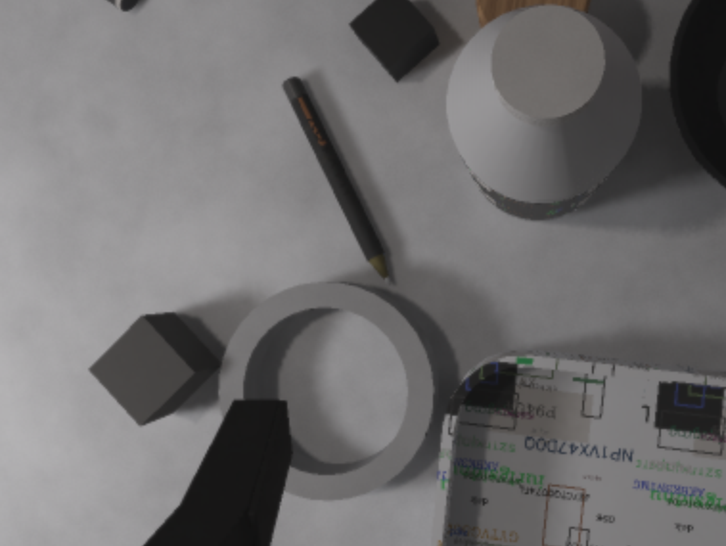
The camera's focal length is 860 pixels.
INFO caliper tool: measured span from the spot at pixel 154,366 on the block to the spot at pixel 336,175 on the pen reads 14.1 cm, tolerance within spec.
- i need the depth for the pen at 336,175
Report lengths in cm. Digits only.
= 47.5
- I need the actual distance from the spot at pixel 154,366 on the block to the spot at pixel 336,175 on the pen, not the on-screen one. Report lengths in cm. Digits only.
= 14.1
